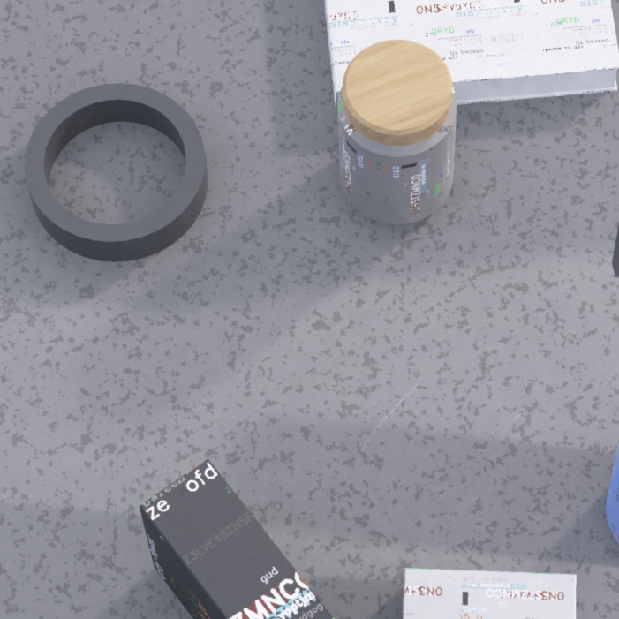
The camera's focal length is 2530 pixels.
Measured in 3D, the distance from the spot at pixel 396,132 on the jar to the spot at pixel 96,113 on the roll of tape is 0.2 metres.
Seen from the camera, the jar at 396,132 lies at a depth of 1.3 metres.
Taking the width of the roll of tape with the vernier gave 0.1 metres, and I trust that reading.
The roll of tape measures 0.1 metres across.
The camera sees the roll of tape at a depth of 1.4 metres.
